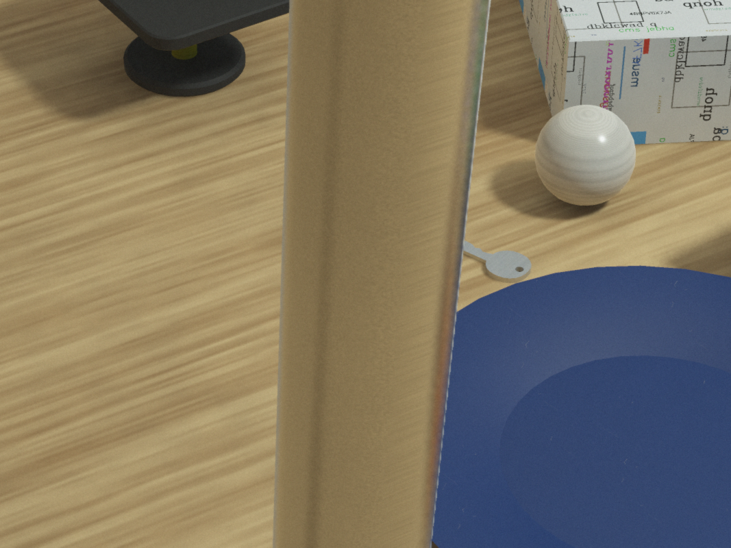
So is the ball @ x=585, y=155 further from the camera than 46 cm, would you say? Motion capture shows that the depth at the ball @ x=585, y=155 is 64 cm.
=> yes
